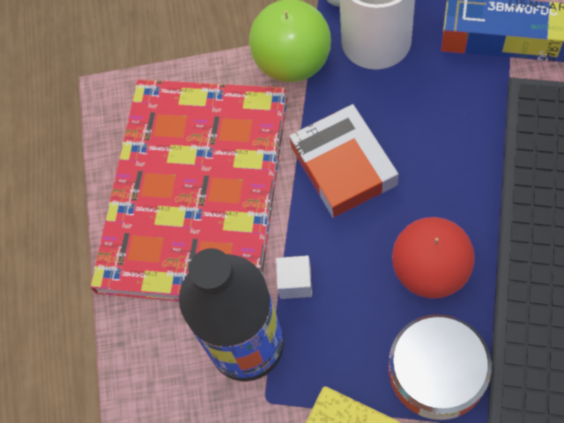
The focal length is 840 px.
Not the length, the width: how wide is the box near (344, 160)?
approx. 7.3 centimetres
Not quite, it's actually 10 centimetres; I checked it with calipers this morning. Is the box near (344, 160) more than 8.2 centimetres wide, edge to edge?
yes
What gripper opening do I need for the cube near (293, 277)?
approx. 4.1 centimetres
